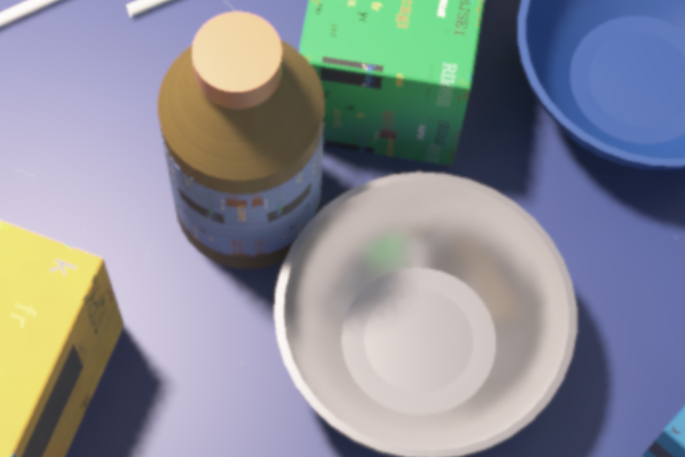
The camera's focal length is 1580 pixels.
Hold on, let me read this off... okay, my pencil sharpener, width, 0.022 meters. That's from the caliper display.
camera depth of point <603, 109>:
0.665 meters
